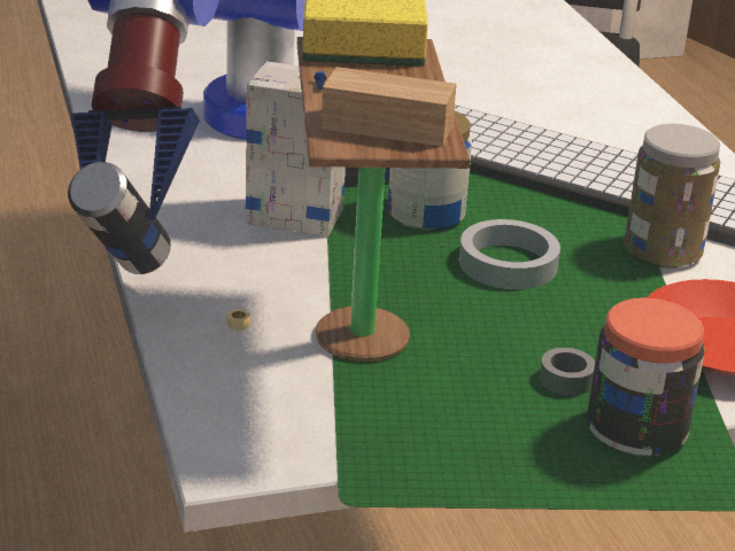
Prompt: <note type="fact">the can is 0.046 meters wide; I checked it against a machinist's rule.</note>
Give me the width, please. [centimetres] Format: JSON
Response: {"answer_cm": 4.6}

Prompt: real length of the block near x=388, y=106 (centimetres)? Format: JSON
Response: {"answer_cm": 9.1}

